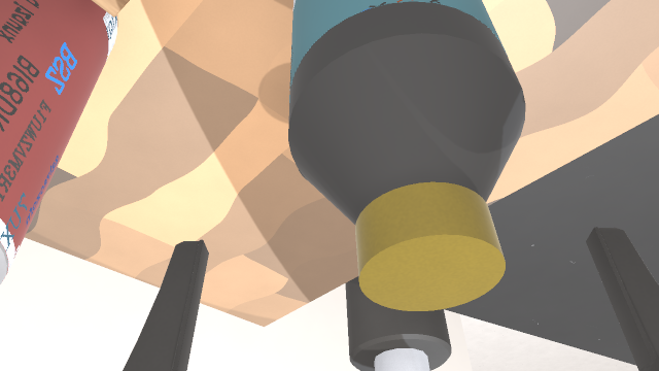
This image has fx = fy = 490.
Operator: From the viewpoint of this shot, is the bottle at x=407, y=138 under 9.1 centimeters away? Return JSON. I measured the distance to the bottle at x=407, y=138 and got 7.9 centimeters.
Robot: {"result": true}
